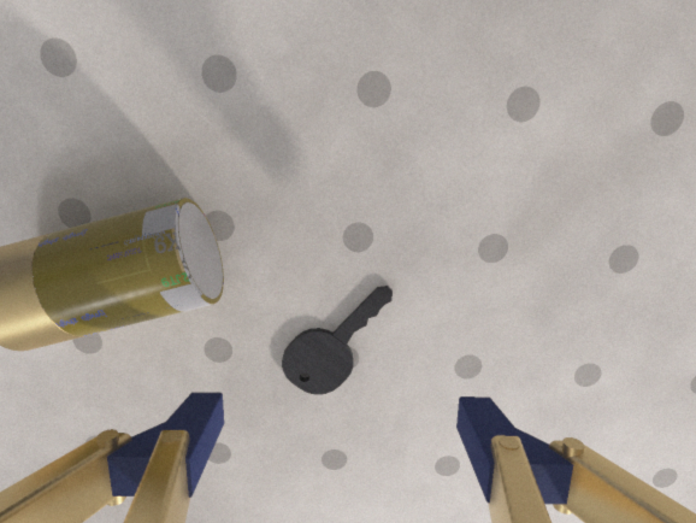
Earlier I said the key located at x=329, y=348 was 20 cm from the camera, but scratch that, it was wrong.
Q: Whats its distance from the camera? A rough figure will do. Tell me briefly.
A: 16 cm or so.
